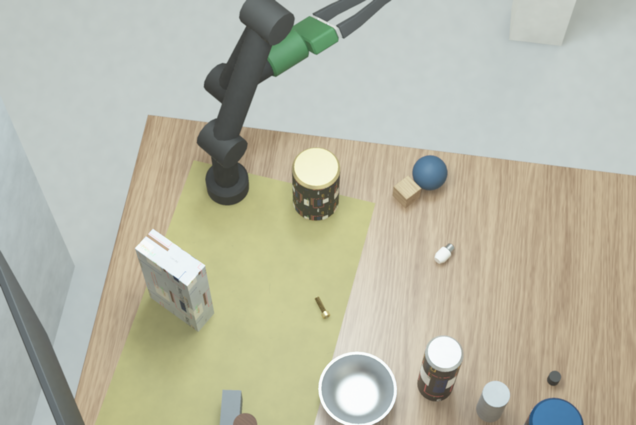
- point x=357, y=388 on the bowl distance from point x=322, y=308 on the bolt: 0.13m
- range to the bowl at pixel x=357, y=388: 1.61m
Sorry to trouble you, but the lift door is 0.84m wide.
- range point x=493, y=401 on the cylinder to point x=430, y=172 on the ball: 0.39m
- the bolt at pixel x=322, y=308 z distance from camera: 1.67m
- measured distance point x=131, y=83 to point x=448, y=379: 1.45m
